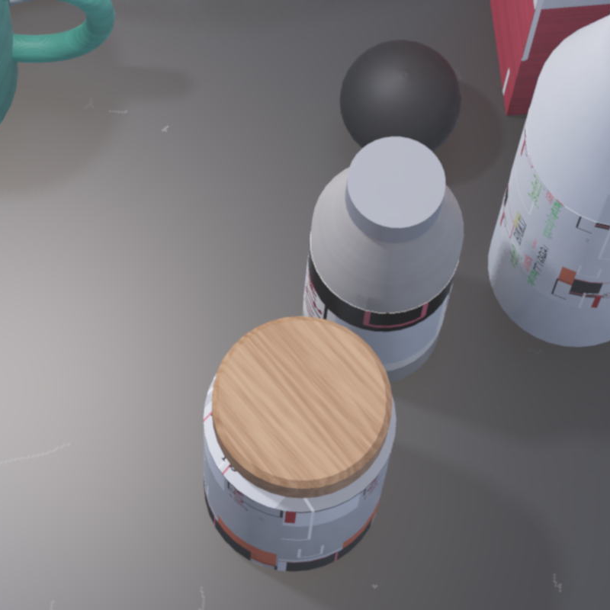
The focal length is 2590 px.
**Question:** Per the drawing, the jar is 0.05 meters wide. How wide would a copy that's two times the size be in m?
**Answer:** 0.1 meters

